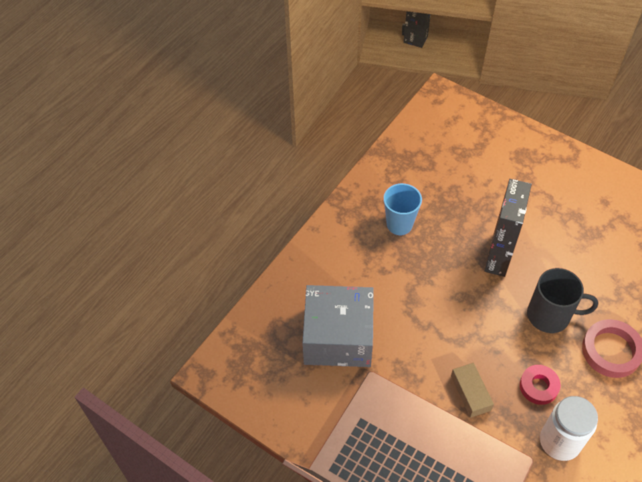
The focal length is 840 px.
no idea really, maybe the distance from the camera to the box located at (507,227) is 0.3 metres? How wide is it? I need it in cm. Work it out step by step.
Distance from the camera ≈ 153.0 cm
Endpoints: (496, 224), (520, 231)
Size in the image = sqrt((520 - 496)^2 + (231 - 224)^2) = 25 px
True size = distance from the camera * size in the image / focal length = 153.0 * 25 / 840 = 4.6 cm
